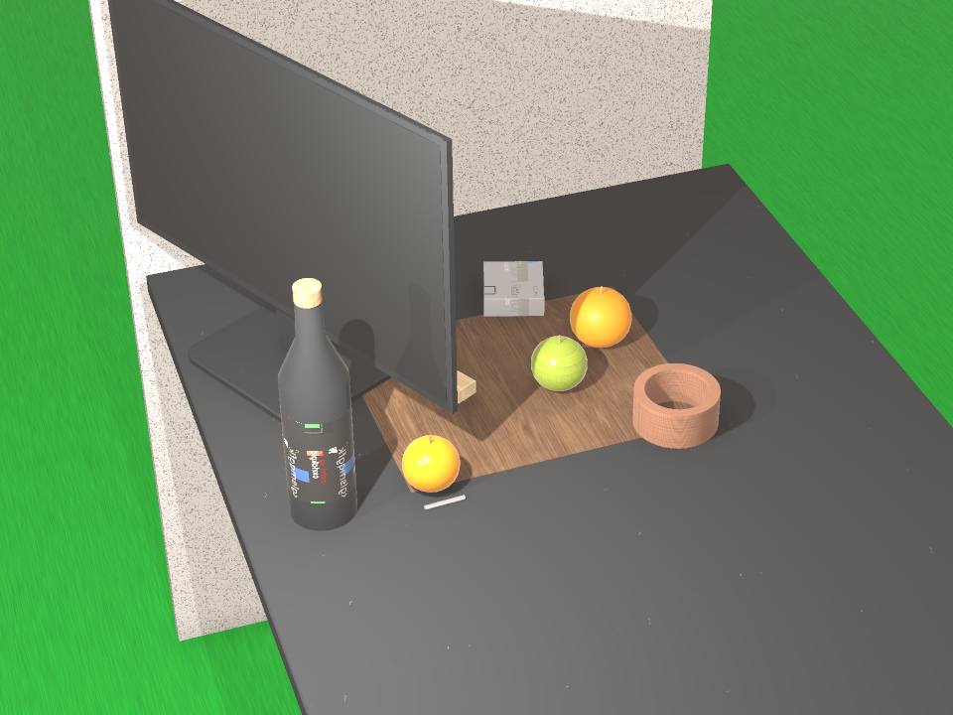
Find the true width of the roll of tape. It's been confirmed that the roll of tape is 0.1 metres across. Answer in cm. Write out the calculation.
Actual size = 10.0 cm (your figure)
So the width is 10.0 cm.
